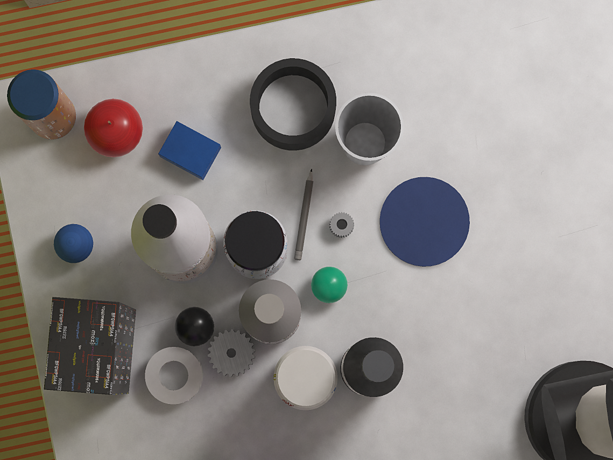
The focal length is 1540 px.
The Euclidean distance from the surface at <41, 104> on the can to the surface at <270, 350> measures 0.37m.
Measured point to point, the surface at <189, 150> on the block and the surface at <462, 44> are 0.33m apart.
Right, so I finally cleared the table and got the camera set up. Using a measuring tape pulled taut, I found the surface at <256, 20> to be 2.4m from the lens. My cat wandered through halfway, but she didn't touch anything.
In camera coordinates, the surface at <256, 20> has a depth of 2.4m.
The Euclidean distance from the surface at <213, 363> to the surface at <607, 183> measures 0.48m.
